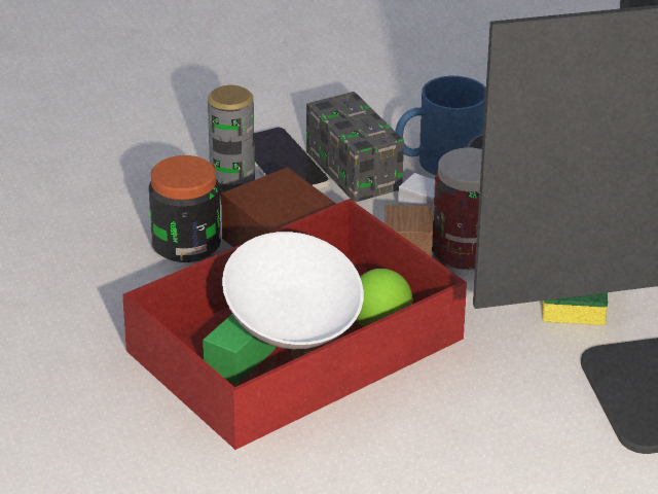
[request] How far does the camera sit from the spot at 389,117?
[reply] The spot at 389,117 is at a depth of 2.47 m.
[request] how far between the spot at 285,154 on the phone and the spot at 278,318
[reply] Taking depth into account, the spot at 285,154 on the phone and the spot at 278,318 are 0.39 m apart.
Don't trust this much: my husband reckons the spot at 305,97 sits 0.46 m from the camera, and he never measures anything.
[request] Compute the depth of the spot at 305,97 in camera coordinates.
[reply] The camera is separated from the spot at 305,97 by 2.51 m.
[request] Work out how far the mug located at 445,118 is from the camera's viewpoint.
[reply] The distance between the lens and the mug located at 445,118 is 2.31 m.
